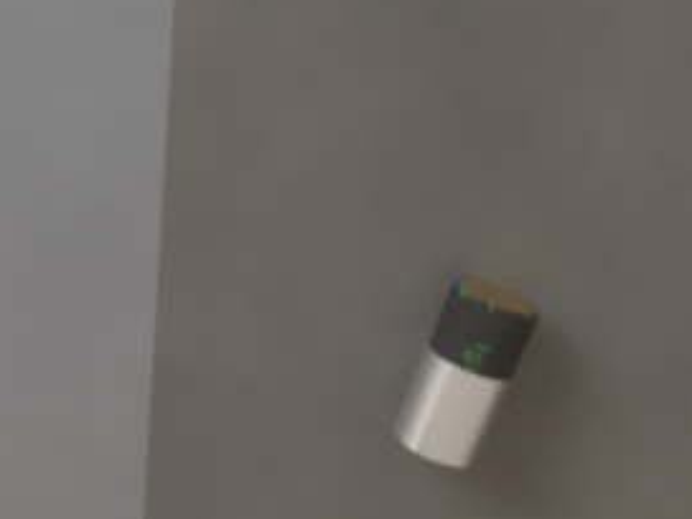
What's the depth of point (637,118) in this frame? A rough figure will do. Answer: 0.37 m.
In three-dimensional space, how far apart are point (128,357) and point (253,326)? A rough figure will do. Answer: 0.05 m.
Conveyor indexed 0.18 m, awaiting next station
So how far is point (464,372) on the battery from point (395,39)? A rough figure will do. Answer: 0.12 m.
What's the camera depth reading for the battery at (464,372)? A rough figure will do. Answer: 0.36 m.
